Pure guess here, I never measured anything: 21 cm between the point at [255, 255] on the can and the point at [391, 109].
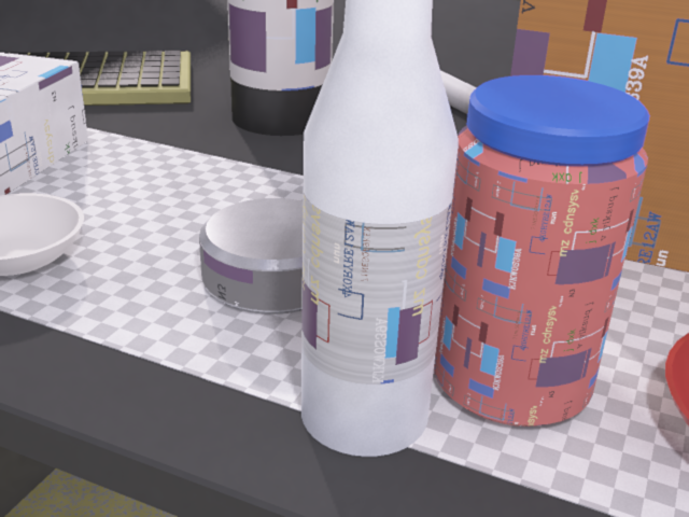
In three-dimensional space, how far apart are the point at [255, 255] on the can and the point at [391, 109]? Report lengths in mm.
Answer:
Going straight from the point at [255, 255] on the can to the point at [391, 109] covers 173 millimetres.
